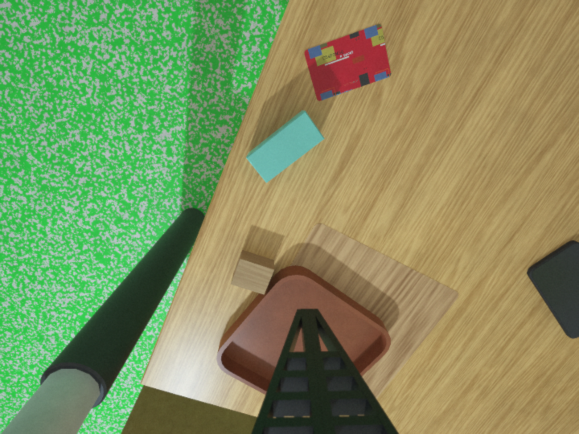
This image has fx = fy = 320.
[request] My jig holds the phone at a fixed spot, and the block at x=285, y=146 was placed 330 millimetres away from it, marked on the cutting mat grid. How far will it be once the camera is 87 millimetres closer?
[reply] 243 millimetres
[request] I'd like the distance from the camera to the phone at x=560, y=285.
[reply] 441 millimetres
